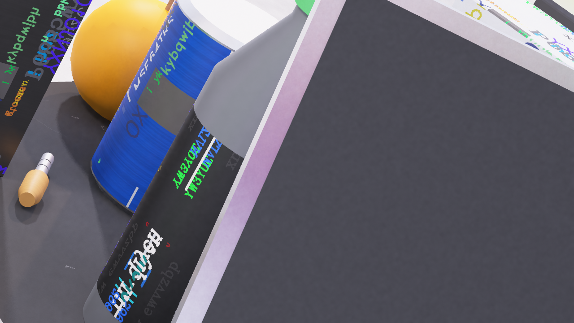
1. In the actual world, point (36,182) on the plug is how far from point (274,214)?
20.4cm
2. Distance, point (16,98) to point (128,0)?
14.7cm
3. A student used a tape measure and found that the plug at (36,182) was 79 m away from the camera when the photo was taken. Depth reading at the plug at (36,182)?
That 79 m doesn't fit this picture. I'd estimate 78.9cm.
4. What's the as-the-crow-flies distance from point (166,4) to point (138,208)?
23.5cm
